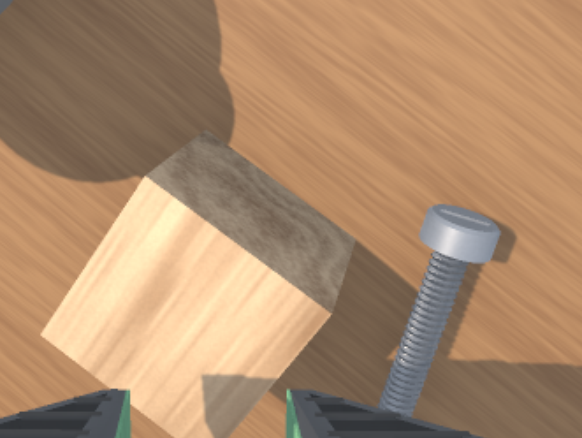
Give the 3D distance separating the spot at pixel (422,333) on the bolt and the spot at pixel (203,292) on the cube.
About 54 millimetres, straight-line.
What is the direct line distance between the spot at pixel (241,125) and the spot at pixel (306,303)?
I'd say 53 millimetres.
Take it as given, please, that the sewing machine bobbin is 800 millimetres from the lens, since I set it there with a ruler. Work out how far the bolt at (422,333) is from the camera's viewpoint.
It's about 190 millimetres away.
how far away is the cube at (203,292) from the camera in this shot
Depth: 160 millimetres.
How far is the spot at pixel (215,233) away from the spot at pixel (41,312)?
83 millimetres
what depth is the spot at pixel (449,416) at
Approximately 206 millimetres.
